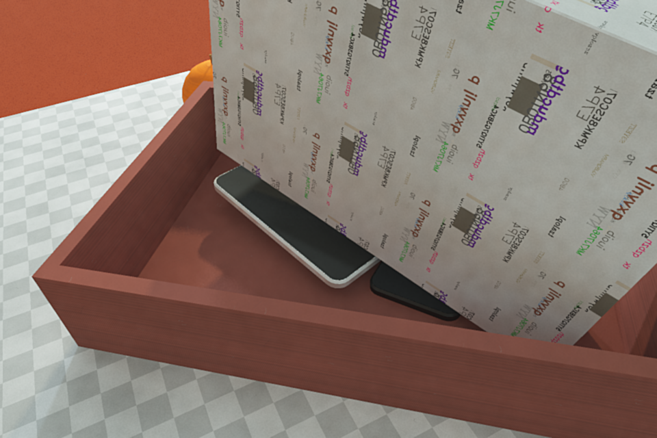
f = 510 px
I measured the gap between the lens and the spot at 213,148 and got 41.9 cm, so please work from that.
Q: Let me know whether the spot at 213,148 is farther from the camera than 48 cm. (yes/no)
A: no
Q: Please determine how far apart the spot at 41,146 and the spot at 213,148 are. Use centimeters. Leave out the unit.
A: 17.4
